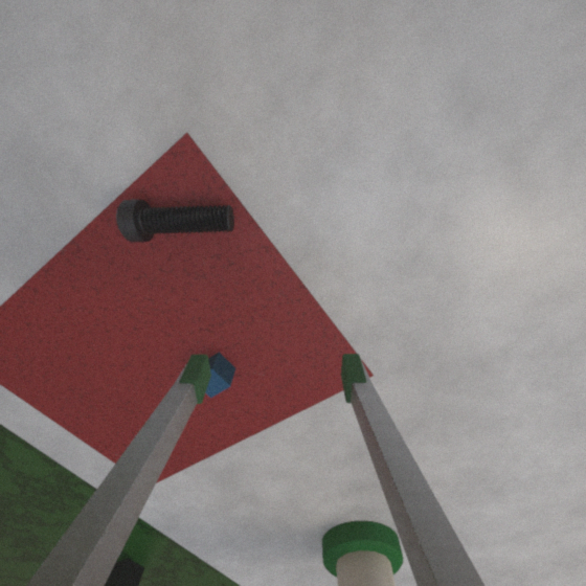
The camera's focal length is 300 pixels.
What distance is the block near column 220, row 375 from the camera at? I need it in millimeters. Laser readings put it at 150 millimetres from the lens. 150 millimetres
